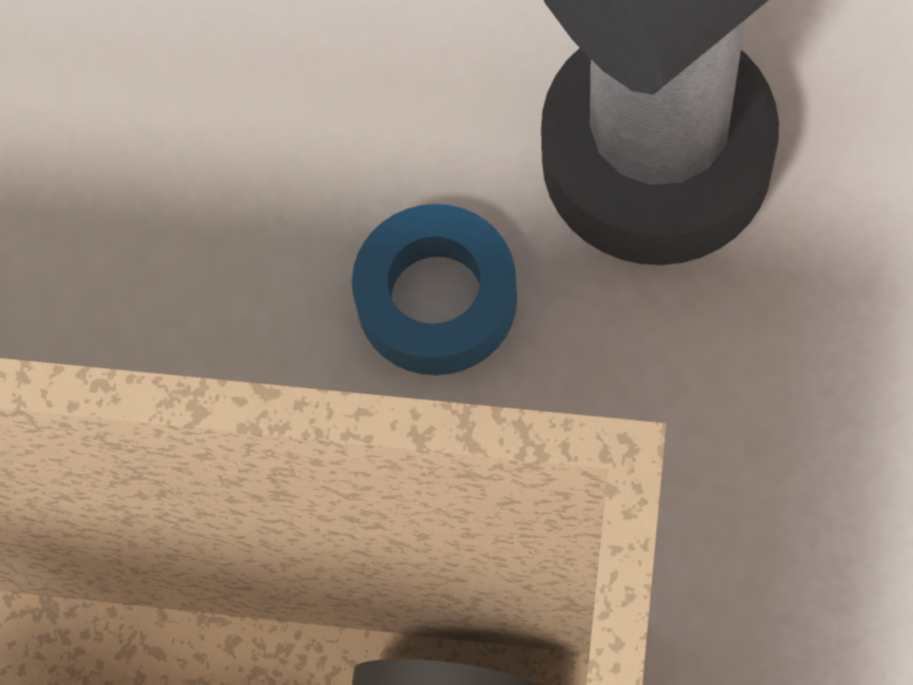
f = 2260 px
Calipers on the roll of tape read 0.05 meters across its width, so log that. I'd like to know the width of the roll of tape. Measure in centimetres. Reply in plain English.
5 cm
